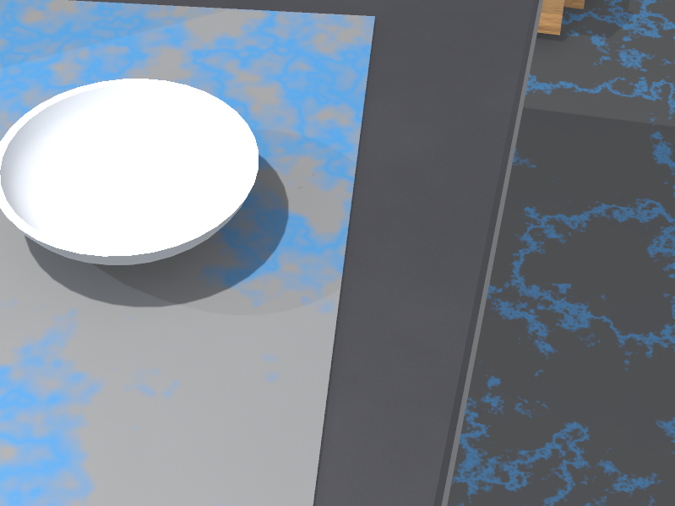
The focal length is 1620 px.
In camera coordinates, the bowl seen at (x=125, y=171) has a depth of 536 millimetres.
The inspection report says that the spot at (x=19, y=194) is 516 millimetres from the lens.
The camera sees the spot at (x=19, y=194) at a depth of 516 millimetres.
